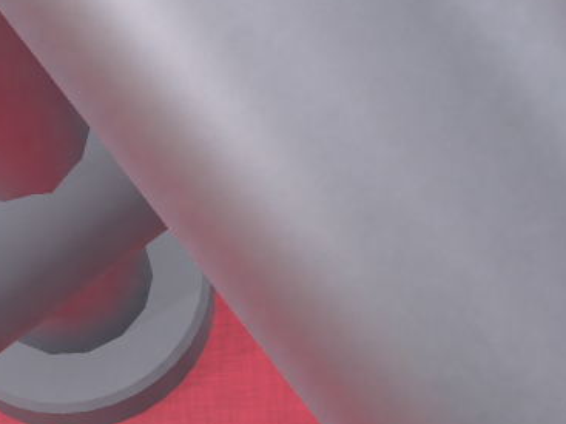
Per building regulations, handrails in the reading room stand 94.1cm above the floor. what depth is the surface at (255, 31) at 19.2cm
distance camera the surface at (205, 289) 68.4cm
